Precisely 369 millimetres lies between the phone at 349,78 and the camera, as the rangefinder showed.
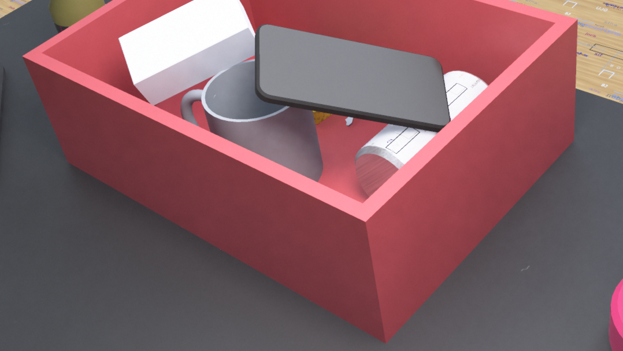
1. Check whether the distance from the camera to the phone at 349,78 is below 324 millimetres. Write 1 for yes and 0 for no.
0
